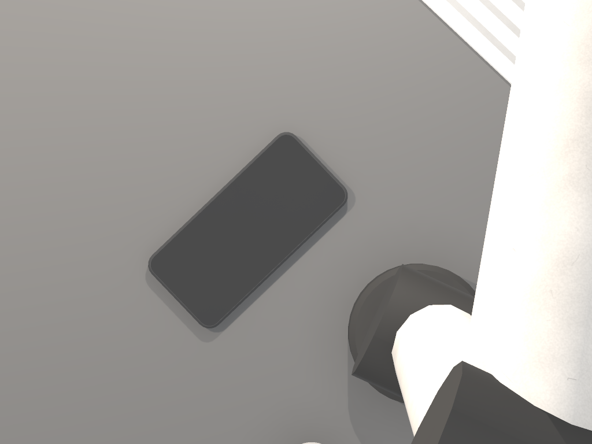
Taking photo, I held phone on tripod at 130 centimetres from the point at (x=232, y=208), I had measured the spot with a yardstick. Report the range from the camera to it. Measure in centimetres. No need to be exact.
130 centimetres
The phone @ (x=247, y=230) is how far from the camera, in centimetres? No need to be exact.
approx. 130 centimetres
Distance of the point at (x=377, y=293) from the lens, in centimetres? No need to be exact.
approx. 127 centimetres
